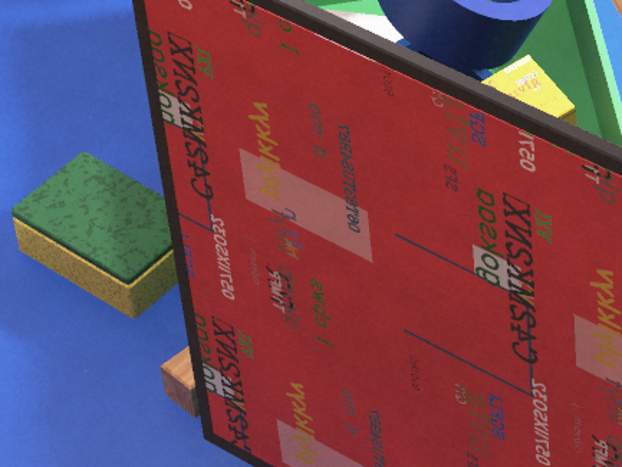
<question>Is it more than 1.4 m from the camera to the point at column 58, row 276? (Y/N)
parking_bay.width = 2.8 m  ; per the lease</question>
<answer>Y</answer>
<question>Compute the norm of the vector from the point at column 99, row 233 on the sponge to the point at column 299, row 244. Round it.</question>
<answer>about 0.4 m</answer>
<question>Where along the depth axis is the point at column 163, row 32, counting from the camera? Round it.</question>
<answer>about 1.5 m</answer>
